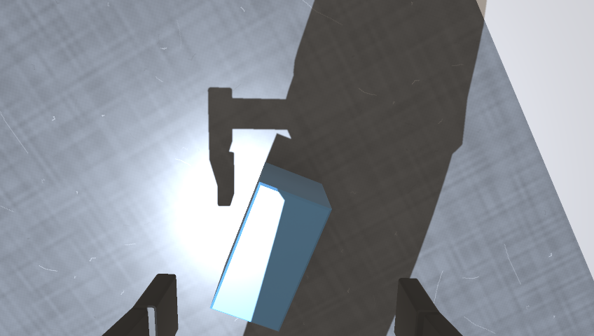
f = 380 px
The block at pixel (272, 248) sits 7 in from the camera.
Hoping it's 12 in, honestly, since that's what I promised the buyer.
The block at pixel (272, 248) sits 7 in from the camera.
